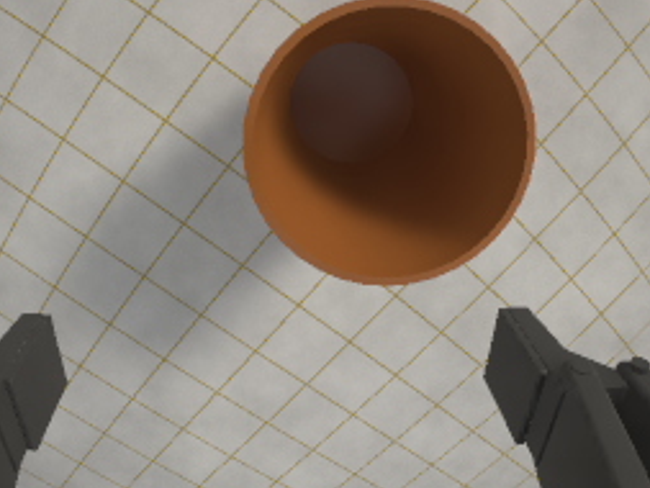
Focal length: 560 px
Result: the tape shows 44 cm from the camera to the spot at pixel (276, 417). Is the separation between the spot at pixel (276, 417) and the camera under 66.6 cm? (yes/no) Yes.
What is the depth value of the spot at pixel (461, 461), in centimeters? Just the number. 47.7
